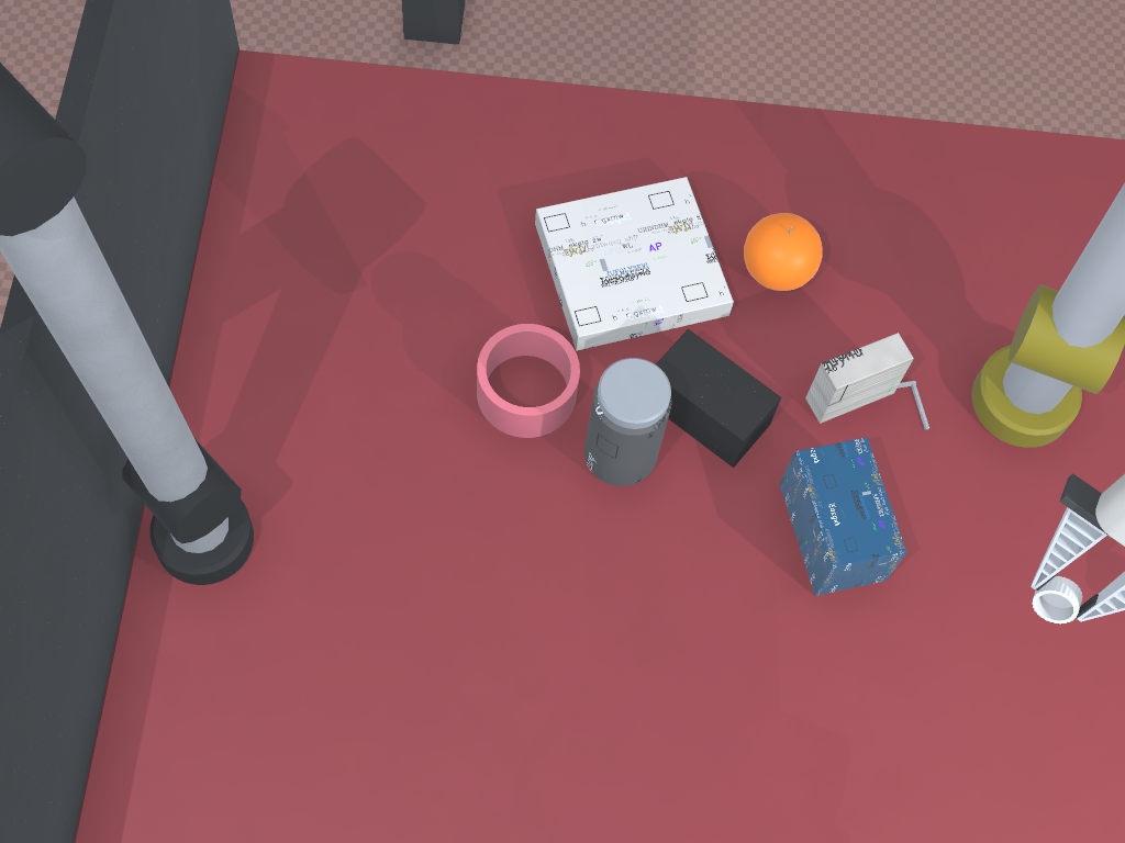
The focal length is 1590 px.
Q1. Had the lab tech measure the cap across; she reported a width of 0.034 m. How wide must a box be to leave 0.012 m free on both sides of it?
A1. 0.058 m

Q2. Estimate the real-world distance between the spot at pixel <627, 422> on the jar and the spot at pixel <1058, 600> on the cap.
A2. about 0.47 m

